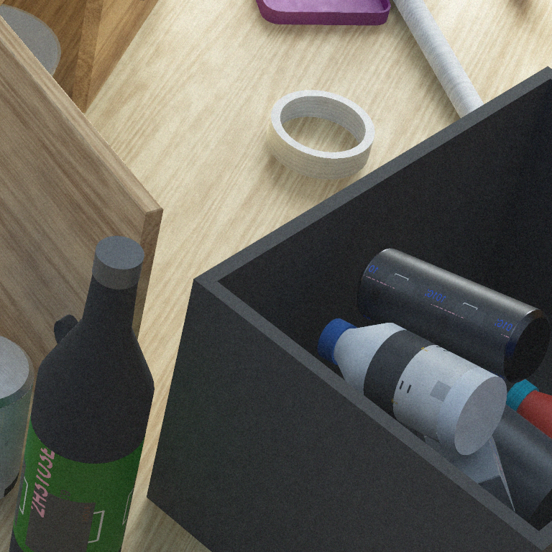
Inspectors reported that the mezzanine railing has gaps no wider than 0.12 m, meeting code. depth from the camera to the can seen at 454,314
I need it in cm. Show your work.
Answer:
Real span ≈ 14.0 cm
Edge pixels: (362, 273), (545, 355)
Span in the image = sqrt((545 - 362)^2 + (355 - 273)^2) = 201 px
Focal length ≈ 2280 px
Distance = focal length * real span / span in the image = 2280 * 14.0 / 201 = 158.8 cm
